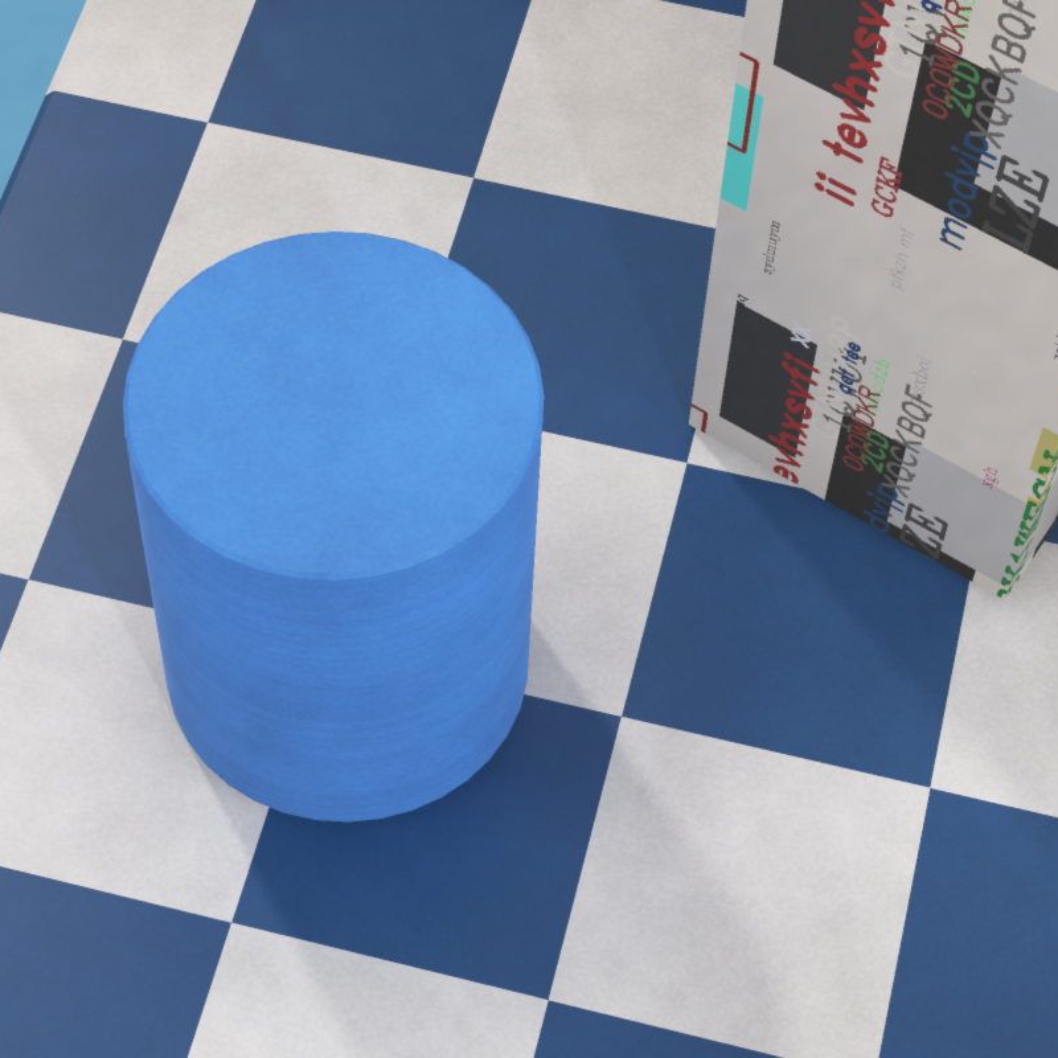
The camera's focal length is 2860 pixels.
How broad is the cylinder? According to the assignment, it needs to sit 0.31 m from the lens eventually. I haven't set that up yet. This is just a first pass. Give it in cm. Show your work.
Distance ~ 42.6 cm
Opposite edges: (139, 514), (535, 538)
Span in the image = sqrt((535 - 139)**2 + (538 - 514)**2) = 397 px
Physical span = distance * span in the image / focal length = 42.6 * 397 / 2860 = 5.9 cm
